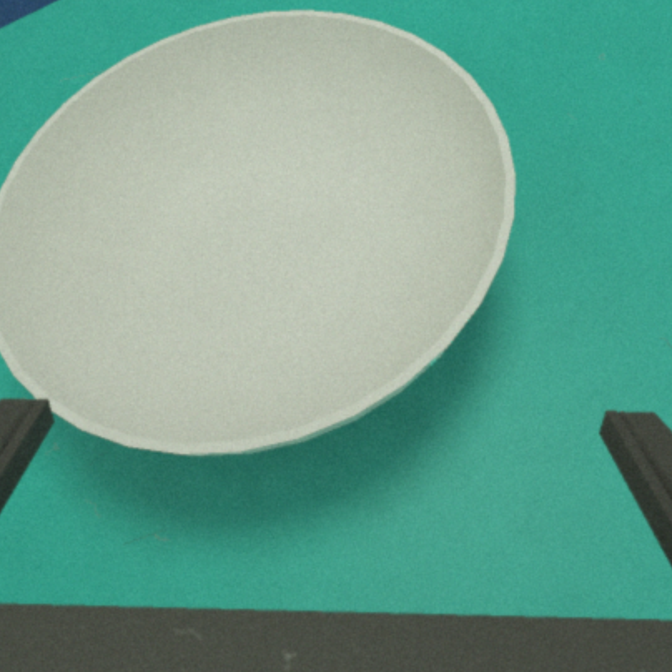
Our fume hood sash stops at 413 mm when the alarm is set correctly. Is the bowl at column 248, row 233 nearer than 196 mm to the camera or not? No.
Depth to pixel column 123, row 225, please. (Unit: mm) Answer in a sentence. The depth is 274 mm.
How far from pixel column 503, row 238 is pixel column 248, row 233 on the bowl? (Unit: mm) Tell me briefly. Straight line: 125 mm.
